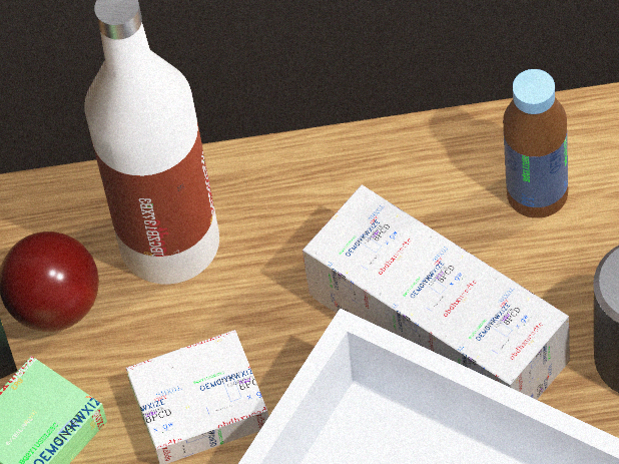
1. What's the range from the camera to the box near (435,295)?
7.5 feet
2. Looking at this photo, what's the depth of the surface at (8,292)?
7.6 feet
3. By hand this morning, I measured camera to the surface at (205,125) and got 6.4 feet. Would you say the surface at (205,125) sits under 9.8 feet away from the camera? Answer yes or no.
yes
